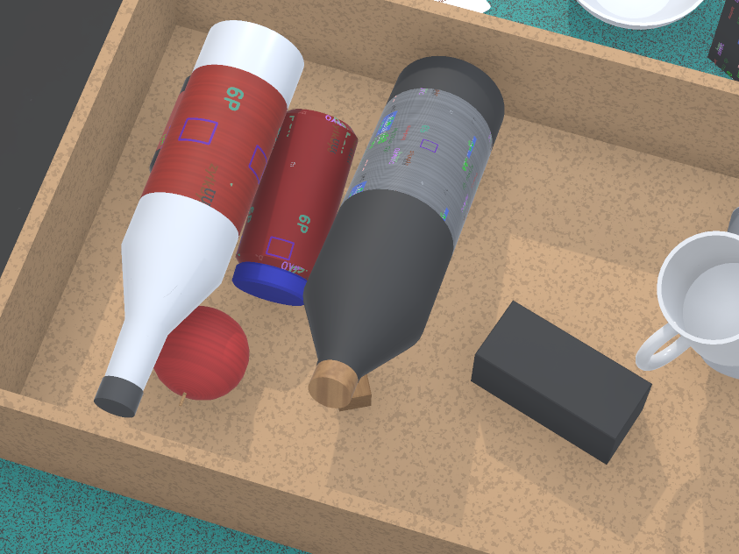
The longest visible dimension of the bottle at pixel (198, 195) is 31 cm.
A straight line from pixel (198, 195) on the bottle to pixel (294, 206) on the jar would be 9 cm long.
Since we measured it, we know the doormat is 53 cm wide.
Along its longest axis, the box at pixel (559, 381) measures 12 cm.
